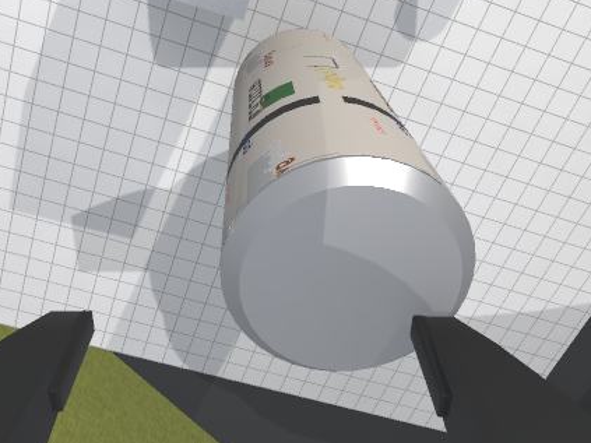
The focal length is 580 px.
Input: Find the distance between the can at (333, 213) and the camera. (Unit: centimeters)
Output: 11.1
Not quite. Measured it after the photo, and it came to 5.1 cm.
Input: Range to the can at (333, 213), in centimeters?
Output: 5.1
